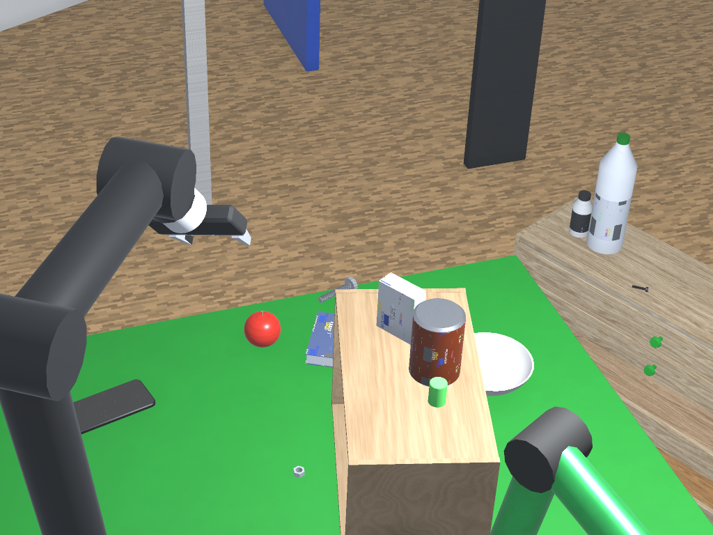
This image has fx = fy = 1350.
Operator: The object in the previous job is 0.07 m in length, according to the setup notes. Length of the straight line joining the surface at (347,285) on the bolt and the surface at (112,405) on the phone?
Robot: approximately 0.5 m
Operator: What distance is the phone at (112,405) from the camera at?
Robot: approximately 2.21 m
